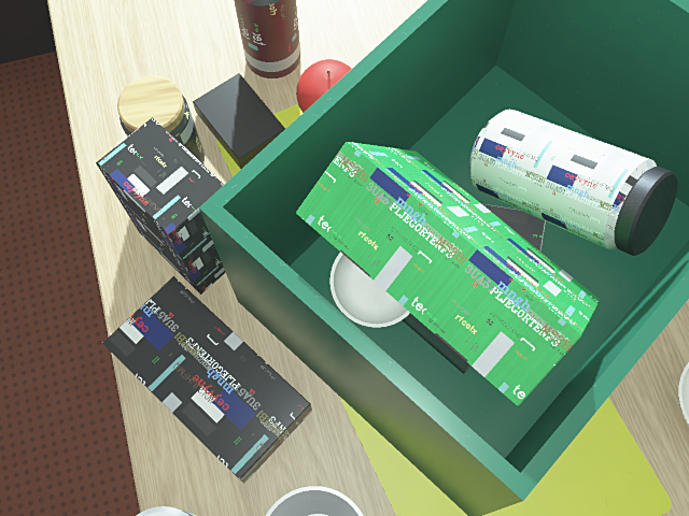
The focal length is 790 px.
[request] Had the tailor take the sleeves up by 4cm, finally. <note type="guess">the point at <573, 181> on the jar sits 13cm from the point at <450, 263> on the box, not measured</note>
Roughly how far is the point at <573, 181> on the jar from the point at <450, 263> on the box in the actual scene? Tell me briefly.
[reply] Roughly 16cm.
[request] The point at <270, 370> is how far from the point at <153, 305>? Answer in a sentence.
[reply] It's about 13cm.
